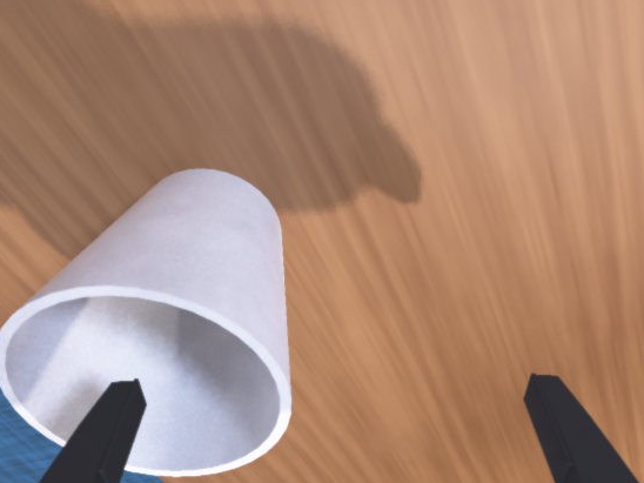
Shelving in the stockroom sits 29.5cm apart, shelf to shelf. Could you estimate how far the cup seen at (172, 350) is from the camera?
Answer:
19.6cm
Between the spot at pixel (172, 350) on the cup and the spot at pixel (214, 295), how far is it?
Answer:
7.8cm
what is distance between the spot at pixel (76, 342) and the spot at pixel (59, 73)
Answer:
9cm
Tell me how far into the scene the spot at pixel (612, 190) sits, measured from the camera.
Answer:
18.9cm
